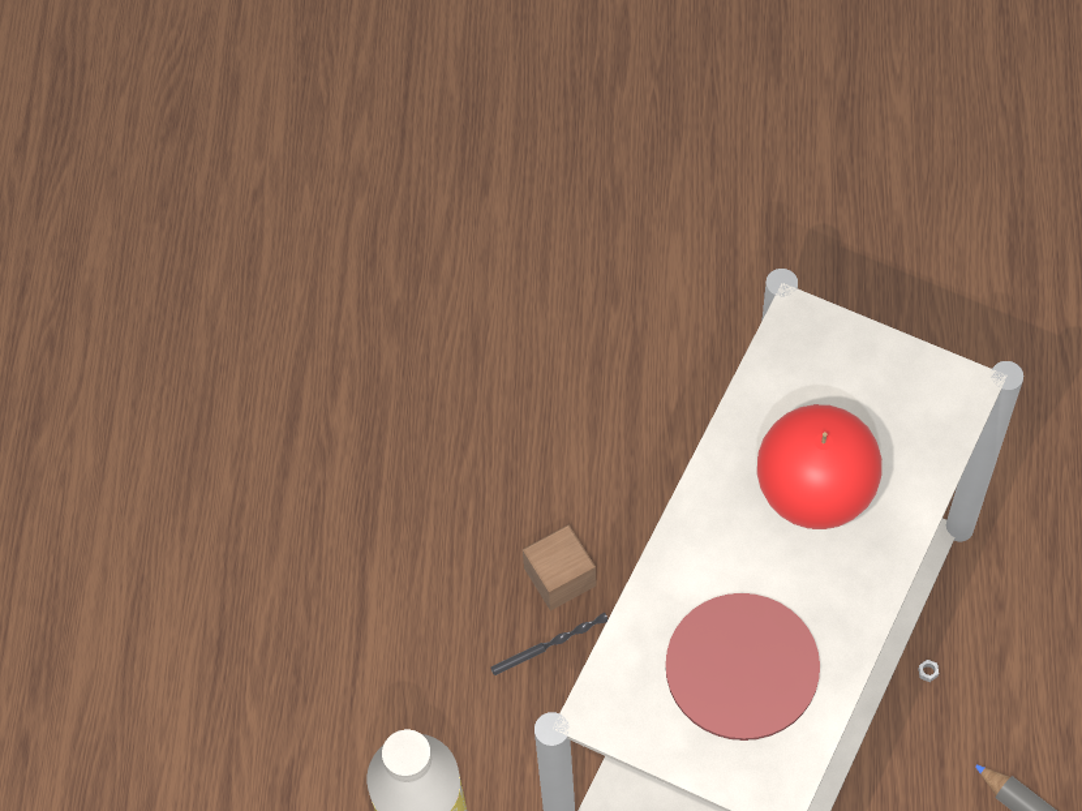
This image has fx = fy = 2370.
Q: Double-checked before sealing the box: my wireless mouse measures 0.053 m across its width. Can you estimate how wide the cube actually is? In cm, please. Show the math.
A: Distance from the camera ≈ 166.1 cm
Opposite edges: (533, 581), (585, 553)
Apparent span = √((585 - 533)² + (581 - 553)²) = 59 px
Actual span = distance from the camera × apparent span / focal length = 166.1 × 59 / 2370 = 4.1 cm
